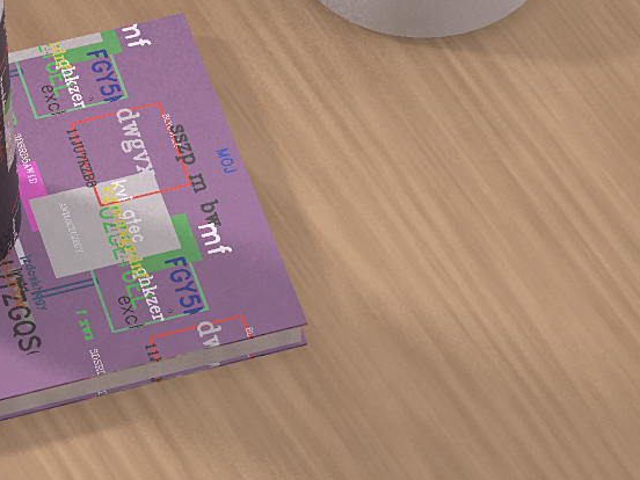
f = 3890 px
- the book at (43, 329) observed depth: 1.37 m.
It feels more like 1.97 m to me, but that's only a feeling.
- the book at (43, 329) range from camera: 1.37 m.
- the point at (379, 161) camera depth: 1.43 m.
